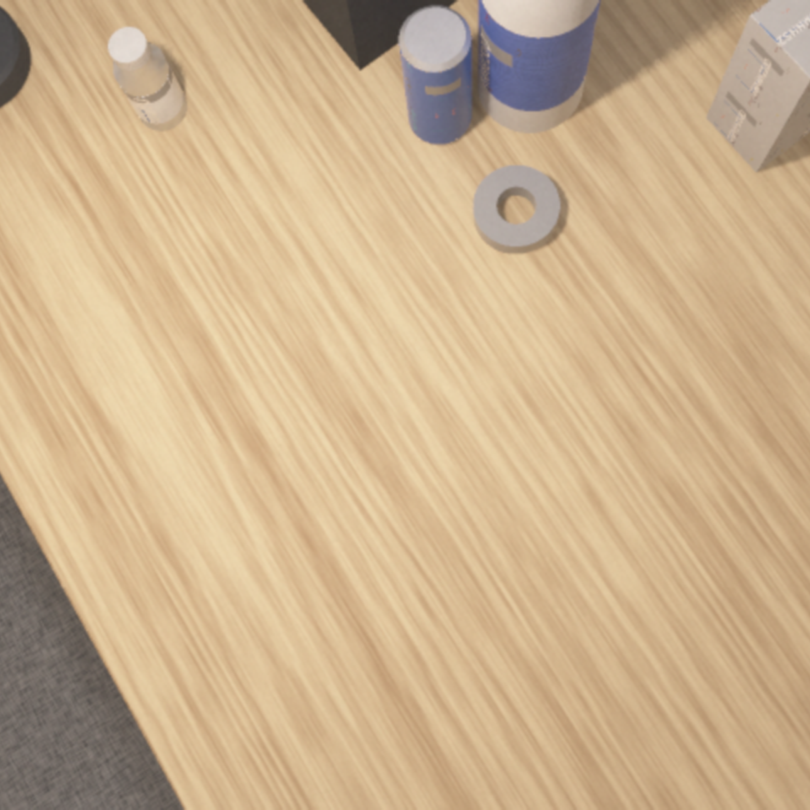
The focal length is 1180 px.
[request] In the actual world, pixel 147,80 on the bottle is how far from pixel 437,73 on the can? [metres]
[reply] 0.236 metres.
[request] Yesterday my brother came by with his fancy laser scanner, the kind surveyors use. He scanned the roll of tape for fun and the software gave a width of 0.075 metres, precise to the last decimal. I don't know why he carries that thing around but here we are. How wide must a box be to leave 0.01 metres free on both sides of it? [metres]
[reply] 0.095 metres.
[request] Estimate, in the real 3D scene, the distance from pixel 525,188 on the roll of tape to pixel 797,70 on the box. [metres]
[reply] 0.247 metres.
